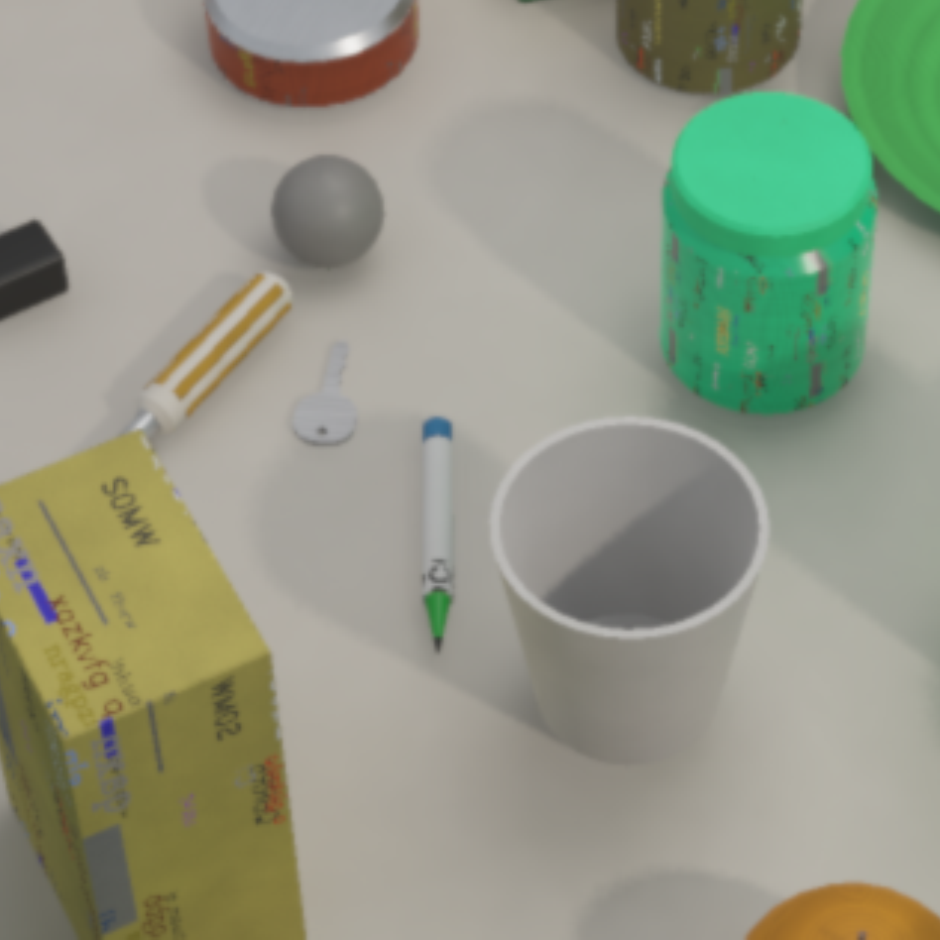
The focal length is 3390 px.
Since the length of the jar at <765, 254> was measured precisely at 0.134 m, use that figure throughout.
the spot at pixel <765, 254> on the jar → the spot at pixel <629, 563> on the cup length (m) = 0.135
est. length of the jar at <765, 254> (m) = 0.134
